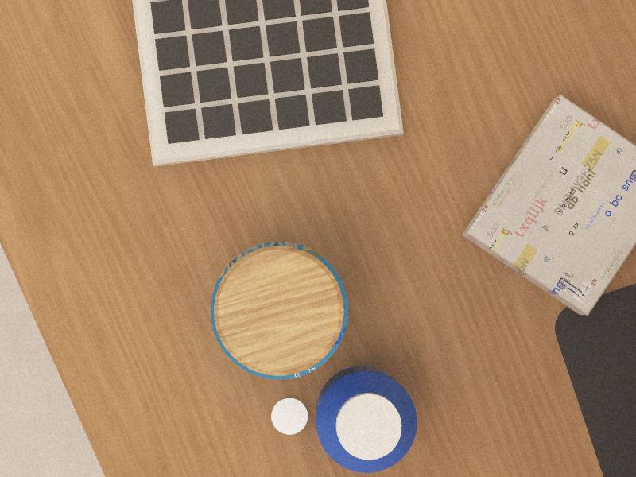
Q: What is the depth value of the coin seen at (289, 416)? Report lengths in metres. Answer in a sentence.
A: The camera is 0.849 meters from the coin seen at (289, 416).
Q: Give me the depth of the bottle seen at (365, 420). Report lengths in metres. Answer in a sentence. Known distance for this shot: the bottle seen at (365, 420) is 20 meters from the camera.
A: Roughly 0.754 meters. The 20 meters figure must have the wrong number or unit.
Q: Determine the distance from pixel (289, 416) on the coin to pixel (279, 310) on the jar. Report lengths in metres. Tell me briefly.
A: Approximately 0.139 meters.
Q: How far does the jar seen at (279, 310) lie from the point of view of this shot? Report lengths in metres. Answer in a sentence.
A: The depth is 0.723 meters.
